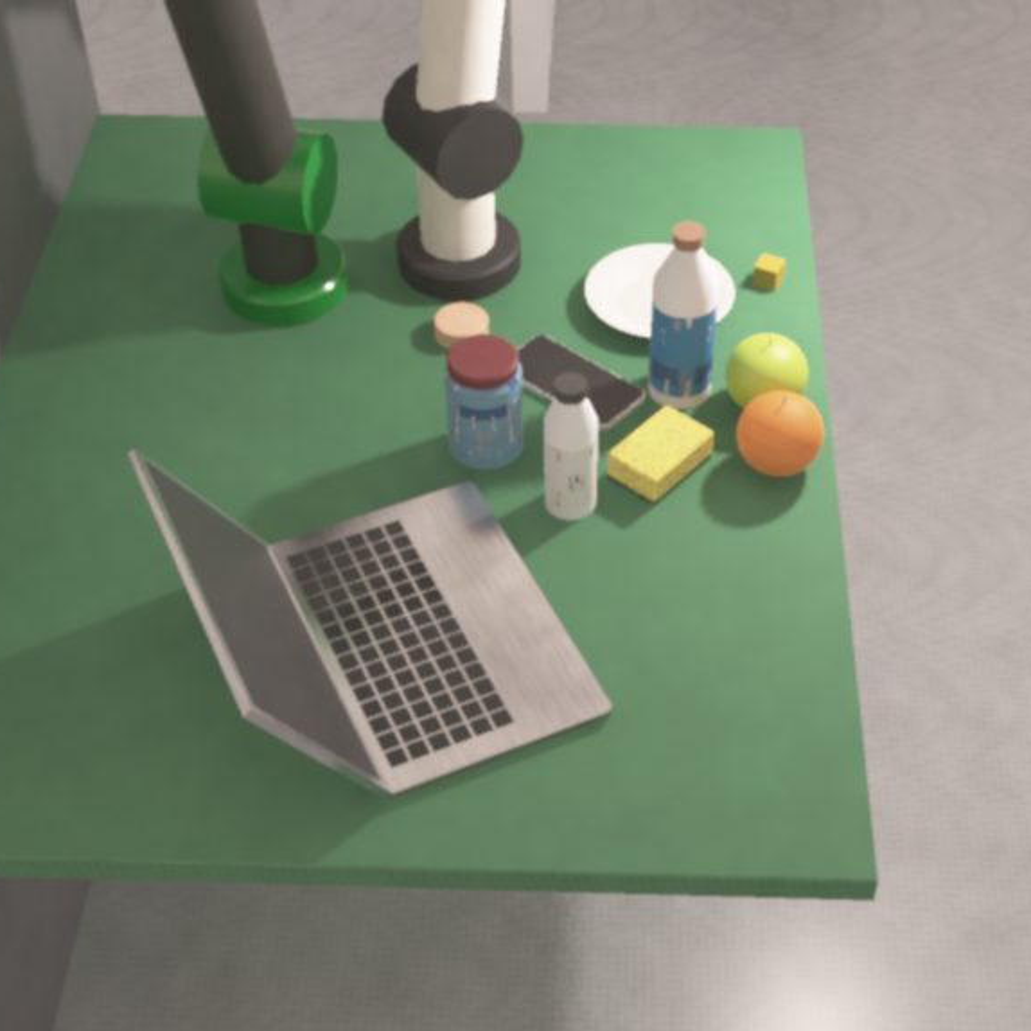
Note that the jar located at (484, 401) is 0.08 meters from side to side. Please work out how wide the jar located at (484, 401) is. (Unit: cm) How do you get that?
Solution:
Actual size ≈ 8.0 cm (given)
So the width is 8.0 cm.
